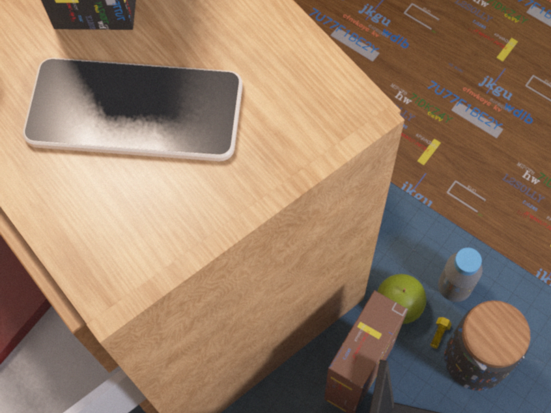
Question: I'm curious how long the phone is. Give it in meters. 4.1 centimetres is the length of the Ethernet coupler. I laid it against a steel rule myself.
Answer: About 0.156 metres.

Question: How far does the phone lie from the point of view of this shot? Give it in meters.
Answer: About 0.63 metres.

